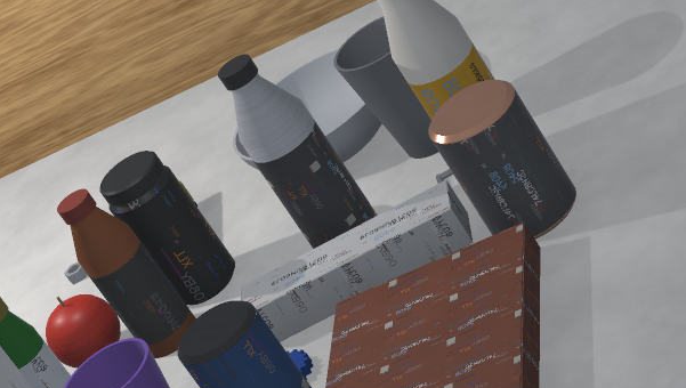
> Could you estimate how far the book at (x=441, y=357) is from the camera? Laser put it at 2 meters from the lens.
In camera coordinates, the book at (x=441, y=357) has a depth of 2 meters.
